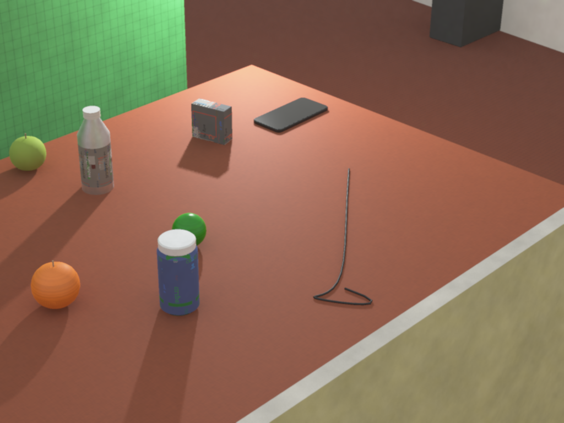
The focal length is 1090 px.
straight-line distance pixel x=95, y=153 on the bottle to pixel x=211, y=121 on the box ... 0.29 m
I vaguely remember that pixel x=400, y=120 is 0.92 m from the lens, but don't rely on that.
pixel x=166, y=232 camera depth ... 1.62 m
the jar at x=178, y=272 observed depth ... 1.6 m
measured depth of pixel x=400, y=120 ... 3.7 m
